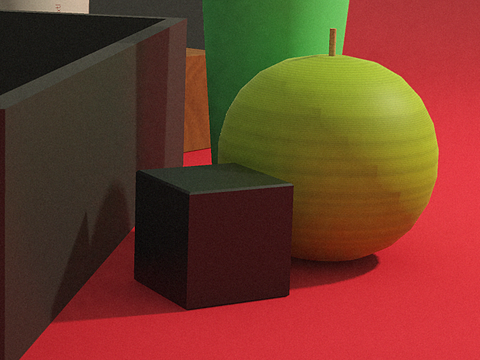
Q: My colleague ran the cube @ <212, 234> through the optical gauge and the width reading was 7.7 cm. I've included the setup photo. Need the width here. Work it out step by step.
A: Actual size ≈ 7.7 cm (from the question)
So the width is 7.7 cm.
